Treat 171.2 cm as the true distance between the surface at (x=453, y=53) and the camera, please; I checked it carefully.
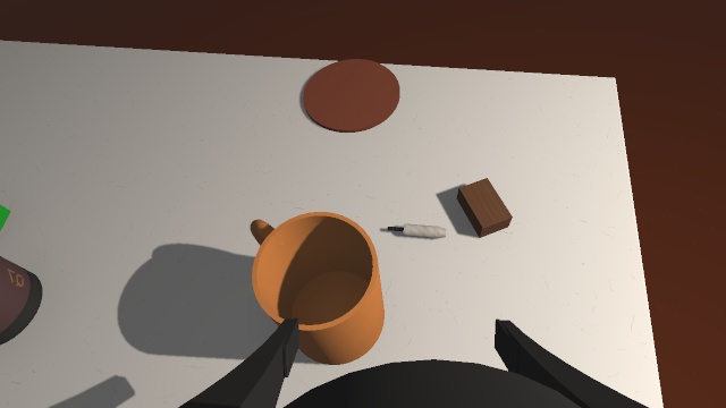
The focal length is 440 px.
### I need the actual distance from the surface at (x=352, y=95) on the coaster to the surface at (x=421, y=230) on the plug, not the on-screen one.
Straight line: 17 cm.

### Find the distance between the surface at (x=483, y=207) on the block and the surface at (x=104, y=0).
240 cm

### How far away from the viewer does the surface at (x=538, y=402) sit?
The camera is 5.8 cm from the surface at (x=538, y=402).

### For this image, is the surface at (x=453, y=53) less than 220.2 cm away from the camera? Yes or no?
Yes.

